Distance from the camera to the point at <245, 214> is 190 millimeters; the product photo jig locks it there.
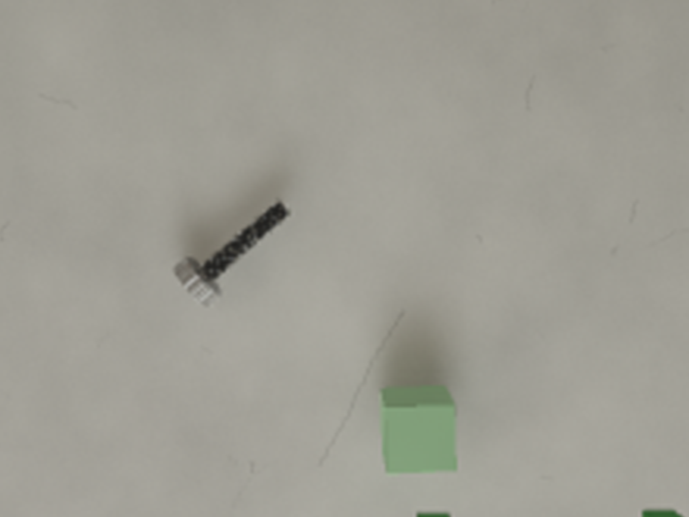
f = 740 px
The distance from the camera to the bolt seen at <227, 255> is 183 millimeters.
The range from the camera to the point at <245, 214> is 190 millimeters.
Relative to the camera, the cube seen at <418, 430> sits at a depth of 178 millimeters.
